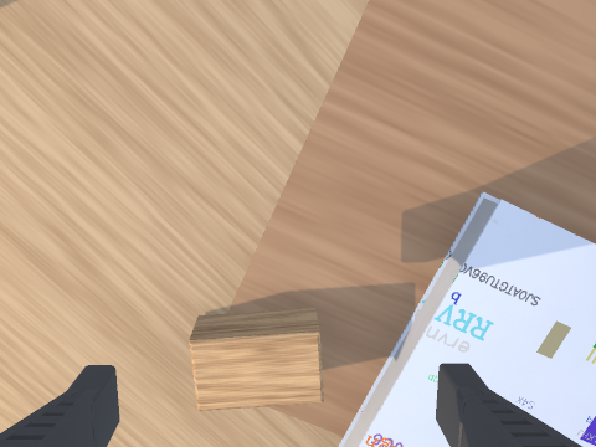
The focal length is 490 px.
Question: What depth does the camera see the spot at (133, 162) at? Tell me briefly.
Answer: It's roughly 198mm from the lens.

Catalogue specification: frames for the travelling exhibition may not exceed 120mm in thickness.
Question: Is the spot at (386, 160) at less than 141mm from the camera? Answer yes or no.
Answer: No

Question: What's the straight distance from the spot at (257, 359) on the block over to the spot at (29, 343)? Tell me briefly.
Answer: The distance is about 107mm.

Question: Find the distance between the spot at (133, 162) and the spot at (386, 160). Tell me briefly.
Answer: About 103mm.

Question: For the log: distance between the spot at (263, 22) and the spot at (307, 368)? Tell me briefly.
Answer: approx 135mm

